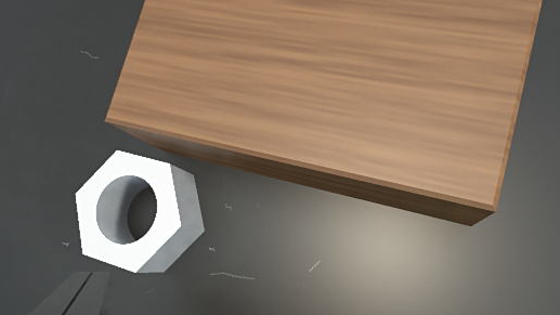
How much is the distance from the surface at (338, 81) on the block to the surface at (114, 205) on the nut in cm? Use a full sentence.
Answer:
The distance from the surface at (338, 81) on the block to the surface at (114, 205) on the nut is 8.2 centimetres.
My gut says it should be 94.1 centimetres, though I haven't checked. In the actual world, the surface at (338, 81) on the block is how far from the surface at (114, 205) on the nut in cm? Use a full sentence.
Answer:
The direct distance between the surface at (338, 81) on the block and the surface at (114, 205) on the nut works out to 8.2 centimetres.
